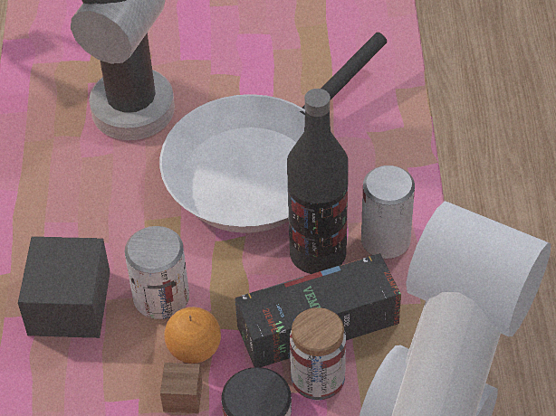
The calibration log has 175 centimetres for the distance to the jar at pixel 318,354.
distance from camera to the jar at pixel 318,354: 175 centimetres
